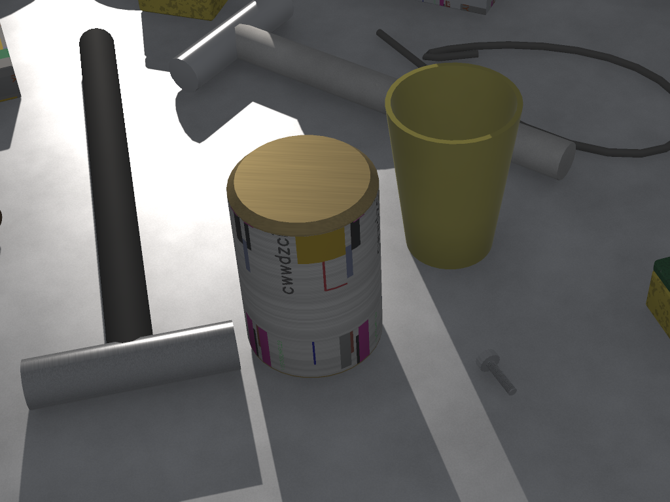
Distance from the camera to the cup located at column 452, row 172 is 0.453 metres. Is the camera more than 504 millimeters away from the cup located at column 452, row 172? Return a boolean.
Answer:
false
